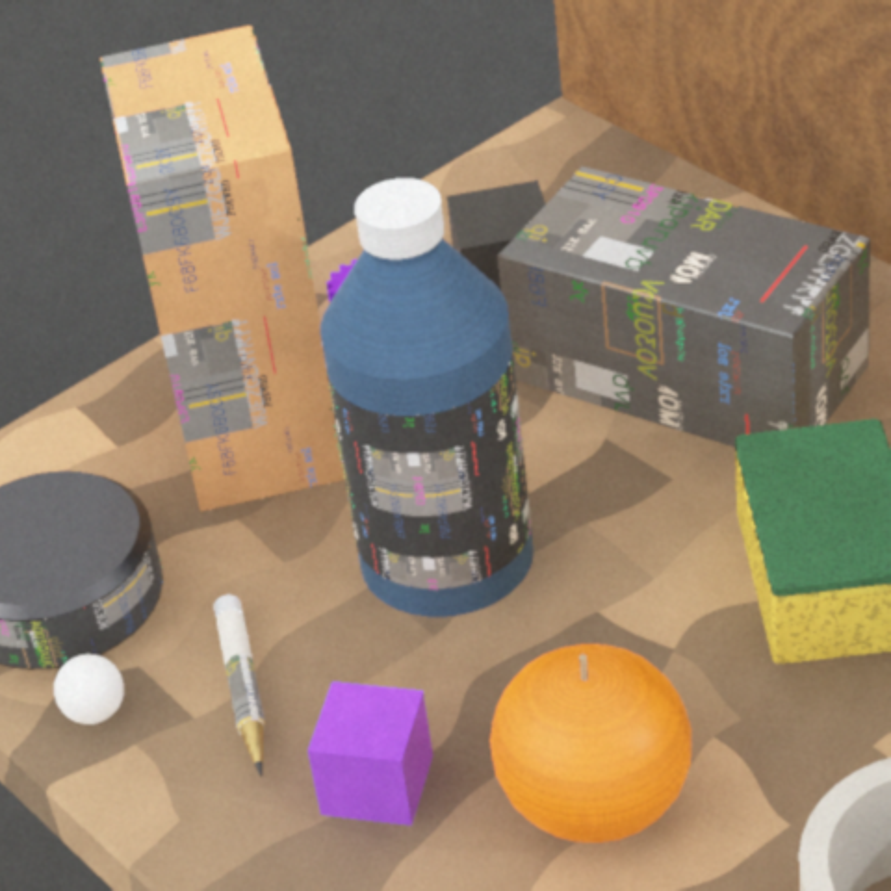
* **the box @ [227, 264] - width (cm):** 6.1
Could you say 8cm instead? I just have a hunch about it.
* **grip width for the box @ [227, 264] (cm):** 6.1
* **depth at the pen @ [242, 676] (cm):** 91.4
